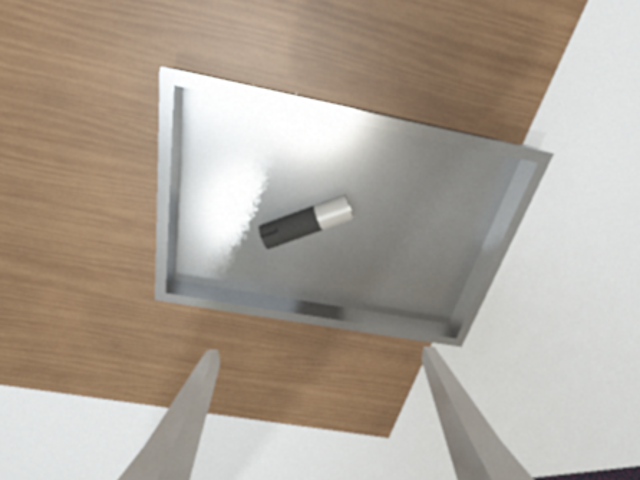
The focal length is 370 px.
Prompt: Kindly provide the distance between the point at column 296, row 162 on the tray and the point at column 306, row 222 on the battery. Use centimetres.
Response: 3.2

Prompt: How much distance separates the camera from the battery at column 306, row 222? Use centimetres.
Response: 19.2

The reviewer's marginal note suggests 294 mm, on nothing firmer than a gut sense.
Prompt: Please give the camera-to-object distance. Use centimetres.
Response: 19.2

